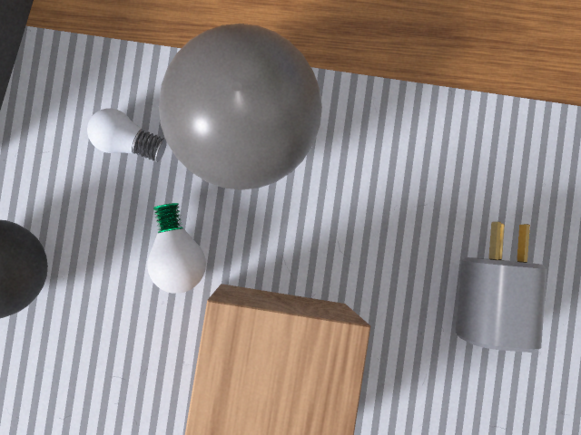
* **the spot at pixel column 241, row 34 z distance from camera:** 18.8 centimetres.
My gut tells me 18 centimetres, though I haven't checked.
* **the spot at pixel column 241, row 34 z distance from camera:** 18.8 centimetres.
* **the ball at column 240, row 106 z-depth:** 18 centimetres.
